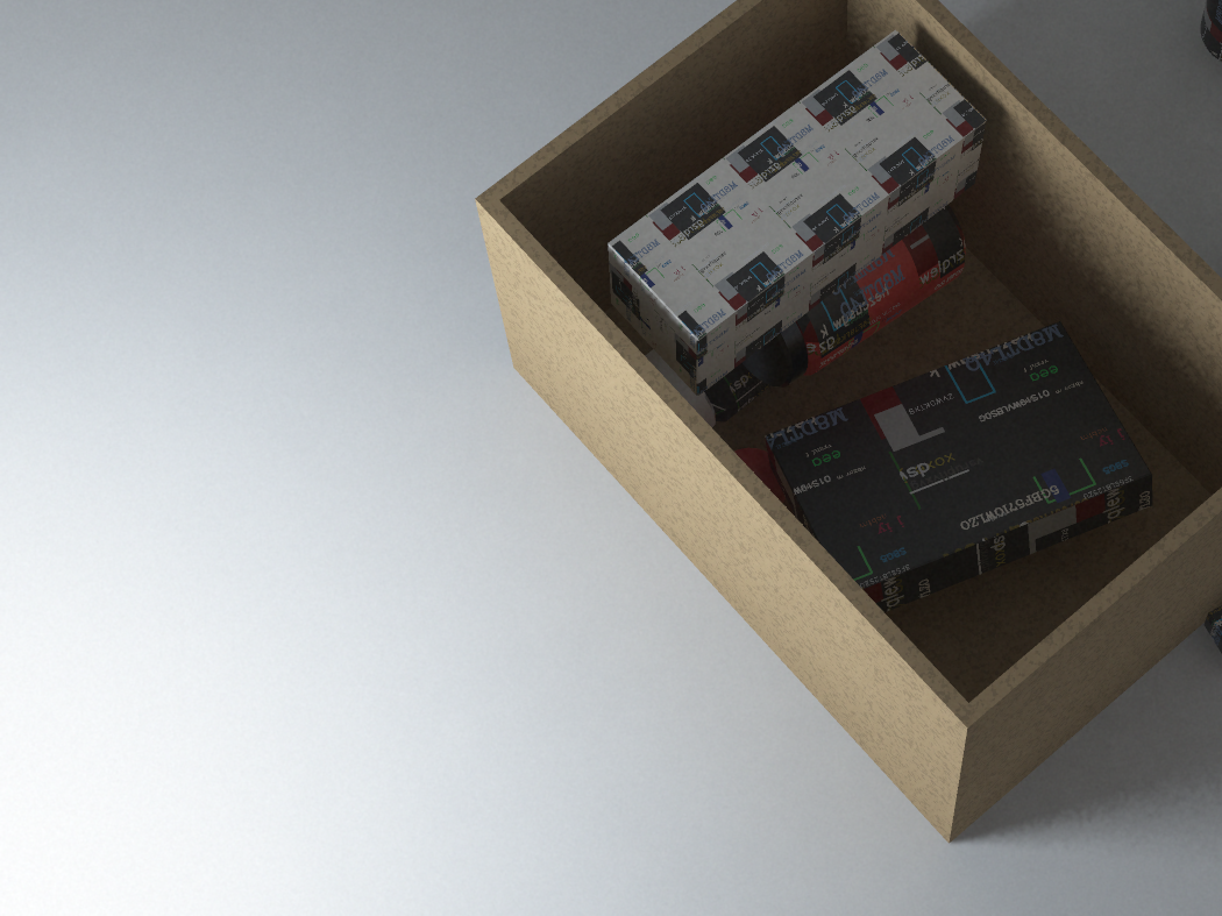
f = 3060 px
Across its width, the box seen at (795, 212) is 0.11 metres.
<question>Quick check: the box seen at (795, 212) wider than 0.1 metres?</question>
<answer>yep</answer>
